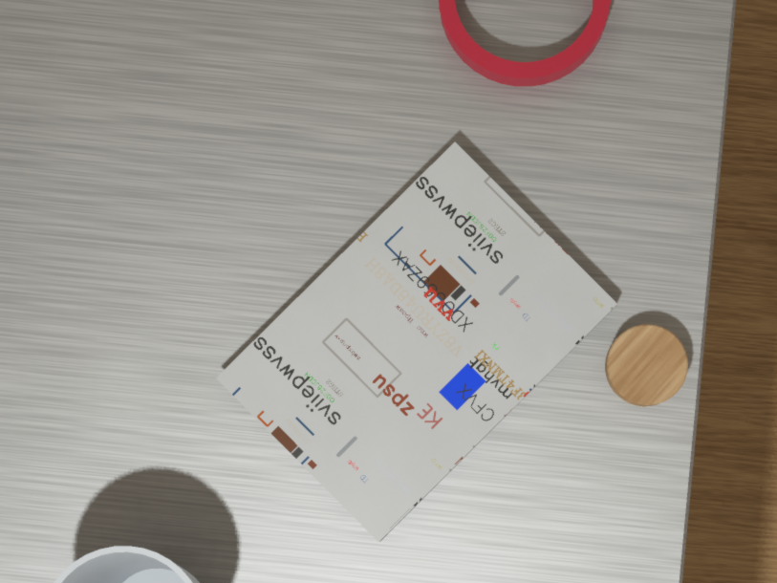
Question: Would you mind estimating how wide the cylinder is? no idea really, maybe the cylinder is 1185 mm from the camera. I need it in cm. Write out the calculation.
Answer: Distance ≈ 110.3 cm
Endpoints: (617, 394), (675, 336)
Size in pixels = sqrt((675 - 617)^2 + (394 - 336)^2) = 82 px
Focal length ≈ 2060 px
Real size = distance * size in pixels / focal length = 110.3 * 82 / 2060 = 4.4 cm
